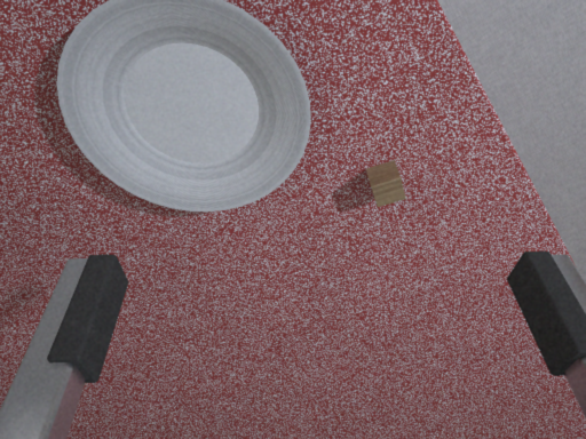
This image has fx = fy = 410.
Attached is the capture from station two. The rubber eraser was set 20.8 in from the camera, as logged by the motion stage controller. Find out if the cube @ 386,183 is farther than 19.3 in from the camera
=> no
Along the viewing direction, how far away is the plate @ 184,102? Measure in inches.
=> 11.5 in
